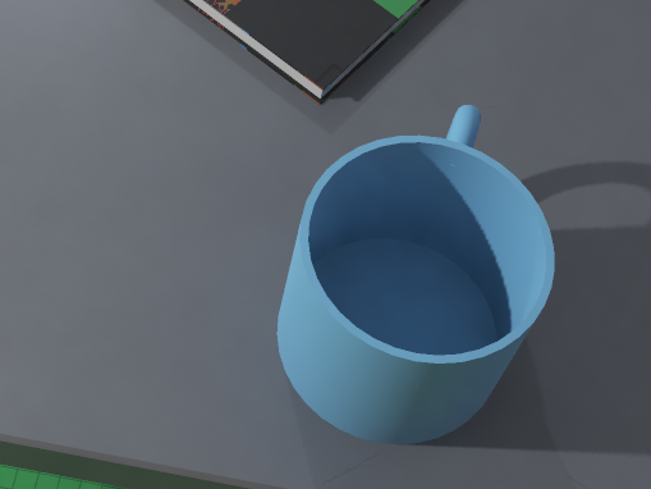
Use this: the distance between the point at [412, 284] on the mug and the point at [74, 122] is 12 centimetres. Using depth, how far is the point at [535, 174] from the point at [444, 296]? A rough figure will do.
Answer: 6 centimetres
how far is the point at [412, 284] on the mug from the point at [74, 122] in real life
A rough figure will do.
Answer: 12 centimetres
